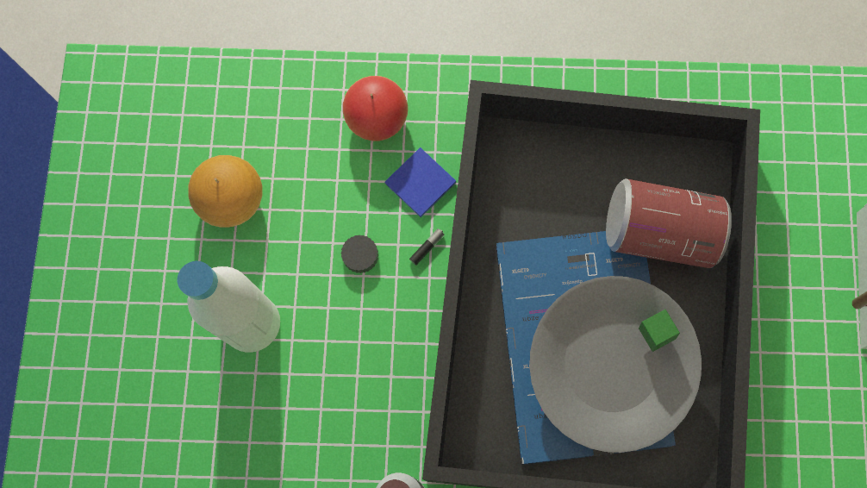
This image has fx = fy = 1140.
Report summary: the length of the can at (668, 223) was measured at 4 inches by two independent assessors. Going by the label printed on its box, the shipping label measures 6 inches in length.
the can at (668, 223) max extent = 4 inches.
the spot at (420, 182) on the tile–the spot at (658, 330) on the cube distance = 10 inches.
